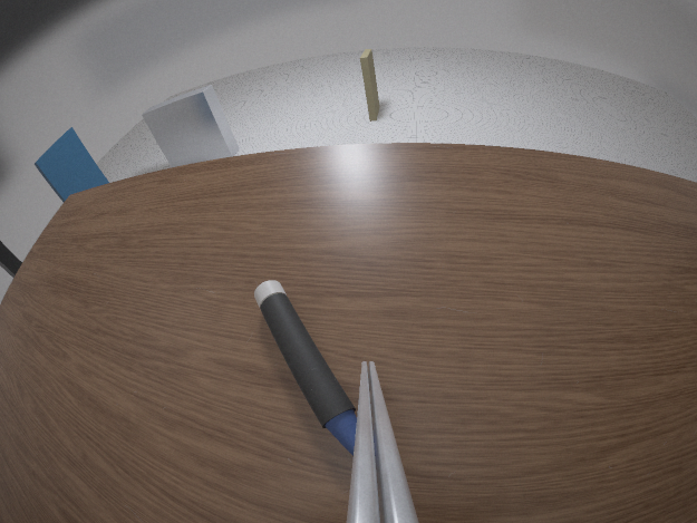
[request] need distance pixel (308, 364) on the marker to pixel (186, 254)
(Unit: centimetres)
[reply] 15.2
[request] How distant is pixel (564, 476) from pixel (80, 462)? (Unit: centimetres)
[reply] 29.9
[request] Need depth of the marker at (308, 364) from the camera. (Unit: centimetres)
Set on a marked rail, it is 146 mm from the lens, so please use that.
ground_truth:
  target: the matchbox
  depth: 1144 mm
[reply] 14.6
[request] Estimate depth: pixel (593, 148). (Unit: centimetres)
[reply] 170.2
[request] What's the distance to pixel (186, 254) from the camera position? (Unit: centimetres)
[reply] 24.2
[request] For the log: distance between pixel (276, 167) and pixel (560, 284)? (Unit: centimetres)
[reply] 27.7
